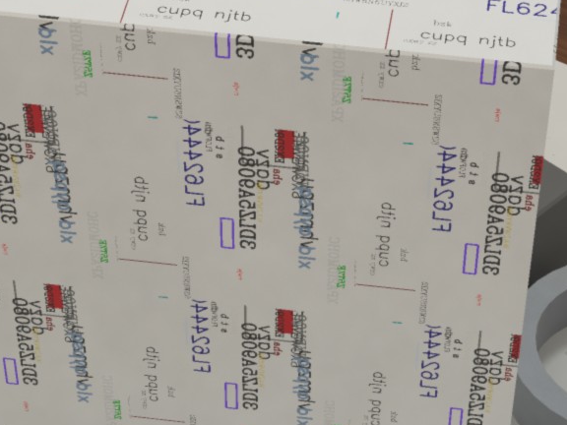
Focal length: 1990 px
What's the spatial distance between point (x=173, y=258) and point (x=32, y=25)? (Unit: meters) 0.088 m
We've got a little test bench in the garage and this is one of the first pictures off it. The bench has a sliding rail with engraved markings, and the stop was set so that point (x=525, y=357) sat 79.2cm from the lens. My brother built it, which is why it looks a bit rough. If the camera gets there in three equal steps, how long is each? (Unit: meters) 0.264 m
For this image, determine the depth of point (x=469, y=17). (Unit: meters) 0.538 m
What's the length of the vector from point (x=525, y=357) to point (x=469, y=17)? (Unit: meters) 0.281 m
